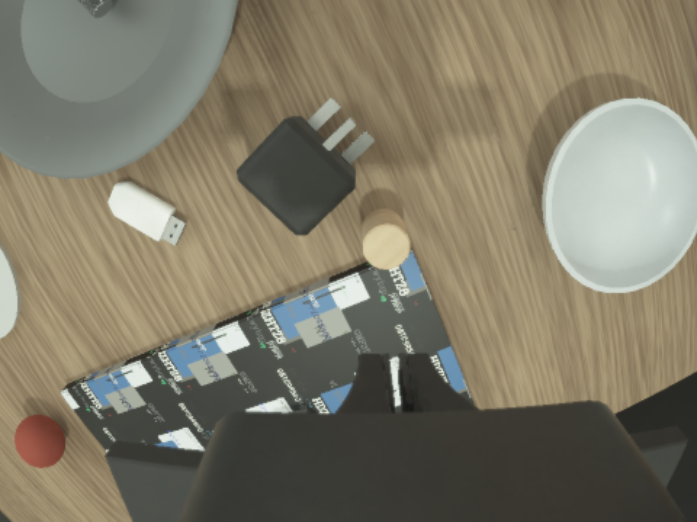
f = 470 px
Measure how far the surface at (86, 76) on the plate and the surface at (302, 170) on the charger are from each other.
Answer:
Roughly 5.1 inches.
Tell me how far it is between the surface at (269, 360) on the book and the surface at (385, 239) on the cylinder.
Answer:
Roughly 3.8 inches.
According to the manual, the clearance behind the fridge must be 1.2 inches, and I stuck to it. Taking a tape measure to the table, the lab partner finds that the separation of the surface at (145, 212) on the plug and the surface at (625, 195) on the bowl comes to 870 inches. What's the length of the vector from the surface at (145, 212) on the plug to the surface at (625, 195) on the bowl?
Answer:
870 inches can't be right. It looks like about 9.9 inches.
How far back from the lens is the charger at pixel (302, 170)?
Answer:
Roughly 7.4 inches.
